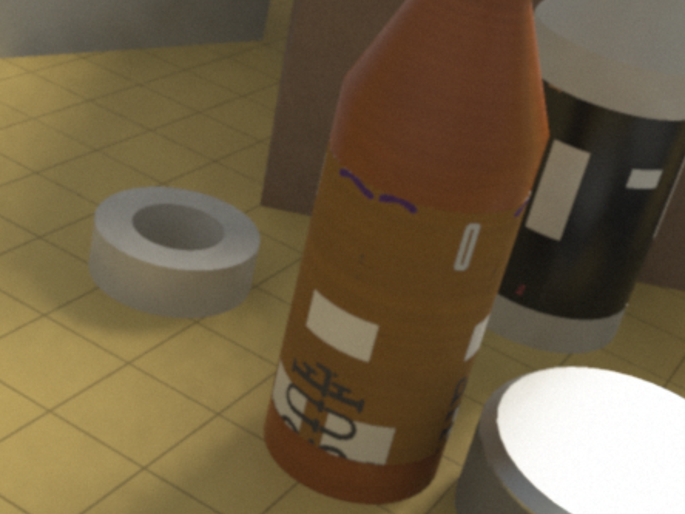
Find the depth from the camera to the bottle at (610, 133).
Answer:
Around 0.387m
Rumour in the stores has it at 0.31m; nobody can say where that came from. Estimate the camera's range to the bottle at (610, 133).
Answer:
Around 0.387m
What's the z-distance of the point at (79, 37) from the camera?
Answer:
Around 0.57m
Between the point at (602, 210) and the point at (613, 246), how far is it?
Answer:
Around 0.016m
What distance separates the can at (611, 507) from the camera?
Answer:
Around 0.3m
